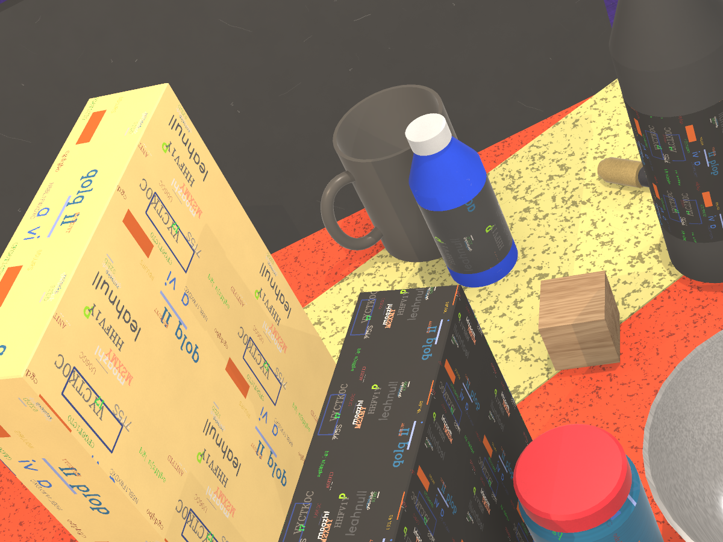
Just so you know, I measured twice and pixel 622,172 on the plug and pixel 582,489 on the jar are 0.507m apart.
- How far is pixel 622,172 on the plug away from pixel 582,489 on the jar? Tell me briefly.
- Straight line: 0.507m.
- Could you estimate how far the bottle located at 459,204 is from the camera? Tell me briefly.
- 1.139m.
